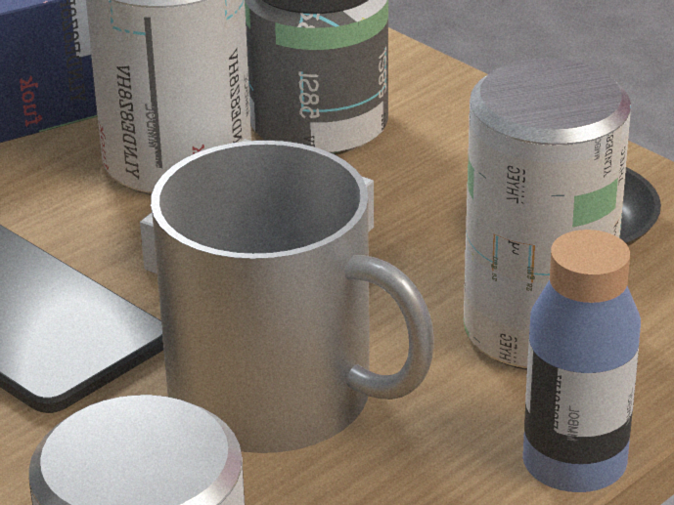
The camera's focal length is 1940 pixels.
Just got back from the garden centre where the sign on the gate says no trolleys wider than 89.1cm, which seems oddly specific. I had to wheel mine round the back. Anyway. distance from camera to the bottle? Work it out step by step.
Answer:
Physical size ≈ 10.9 cm
Edges: (574, 492), (591, 229)
Size in the image = √((591 − 574)² + (492 − 229)²) = 264 px
Depth = focal length × physical size ÷ size in the image = 1940 × 10.9 ÷ 264 = 80.1 cm
